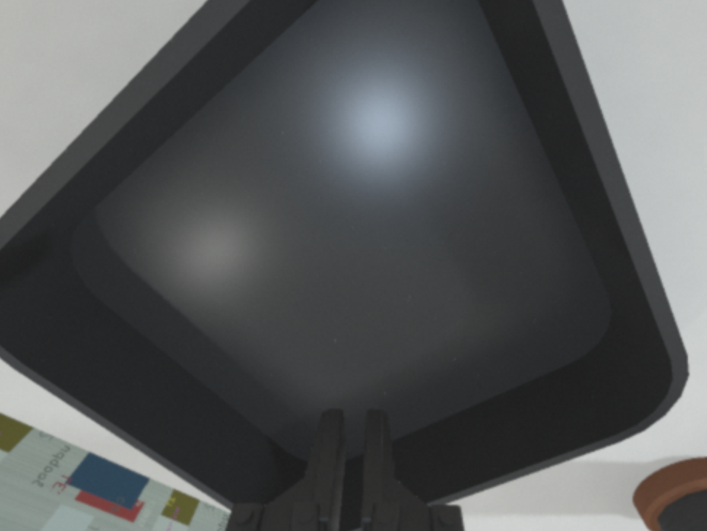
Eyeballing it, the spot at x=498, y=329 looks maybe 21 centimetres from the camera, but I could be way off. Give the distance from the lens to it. 22.7 centimetres
